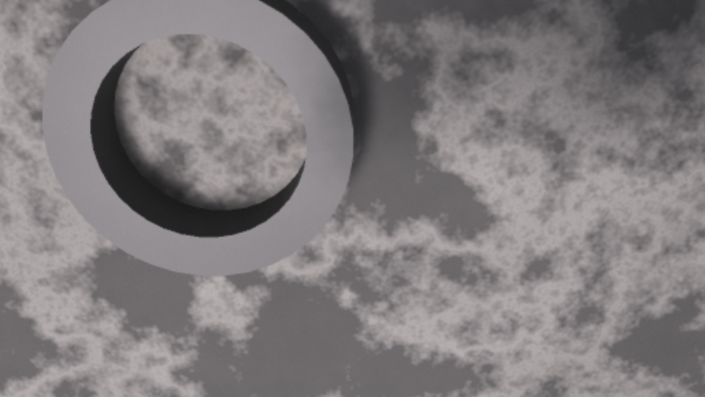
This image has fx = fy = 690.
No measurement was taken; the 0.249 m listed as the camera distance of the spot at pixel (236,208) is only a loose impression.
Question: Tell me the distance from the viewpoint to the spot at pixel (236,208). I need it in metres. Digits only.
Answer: 0.281

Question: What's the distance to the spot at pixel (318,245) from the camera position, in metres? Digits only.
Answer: 0.287

